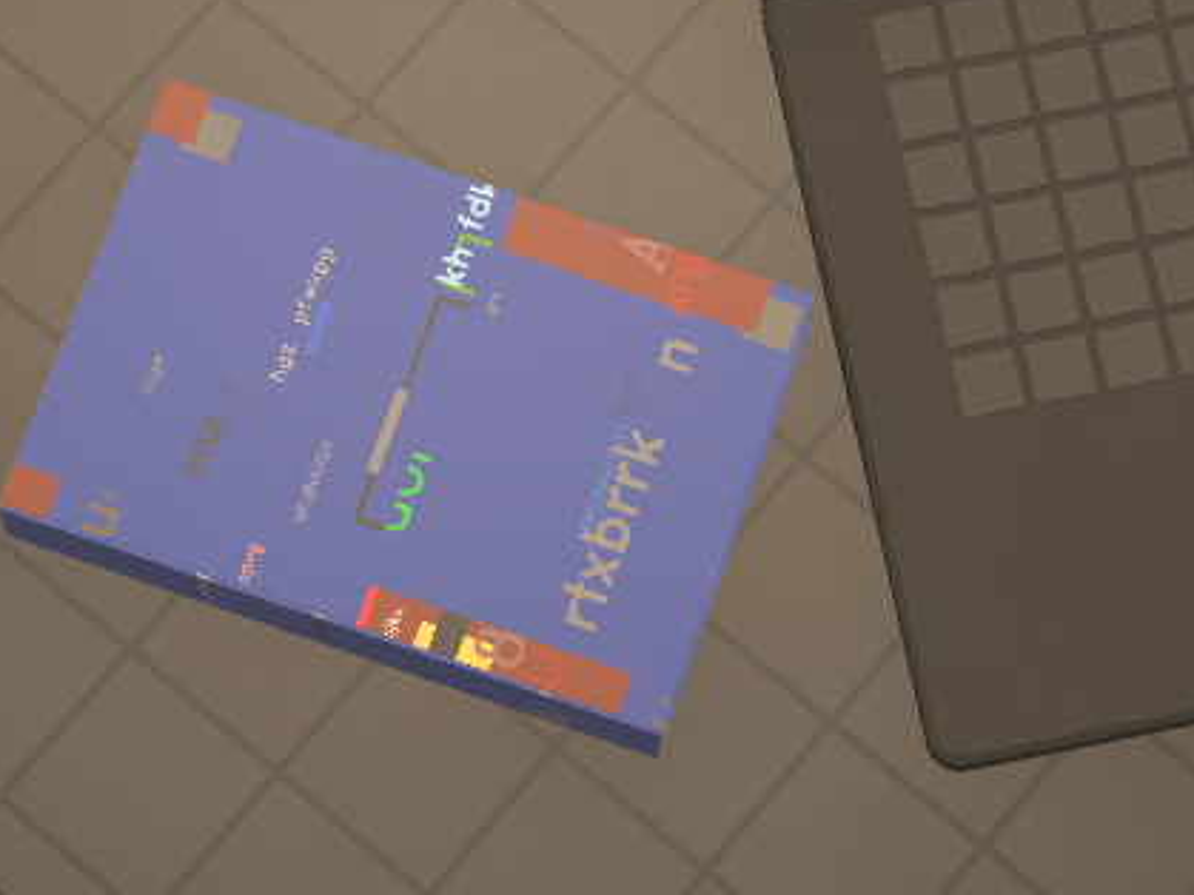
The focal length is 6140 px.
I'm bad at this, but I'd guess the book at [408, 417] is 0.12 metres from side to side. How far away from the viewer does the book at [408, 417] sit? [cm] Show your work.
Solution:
Actual span ≈ 12.4 cm
Opposite edges: (326, 642), (482, 186)
Span in the image = √((482 − 326)² + (642 − 186)²) = 482 px
Distance = focal length × actual span ÷ span in the image = 6140 × 12.4 ÷ 482 = 158.0 cm
